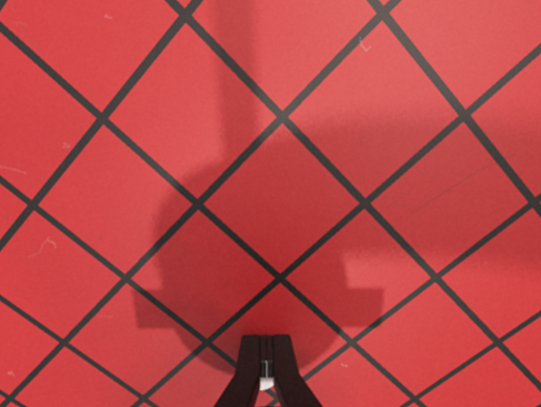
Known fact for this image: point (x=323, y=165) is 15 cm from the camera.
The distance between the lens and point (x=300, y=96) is 14 cm.
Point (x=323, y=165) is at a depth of 15 cm.
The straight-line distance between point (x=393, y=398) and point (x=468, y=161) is 12 cm.
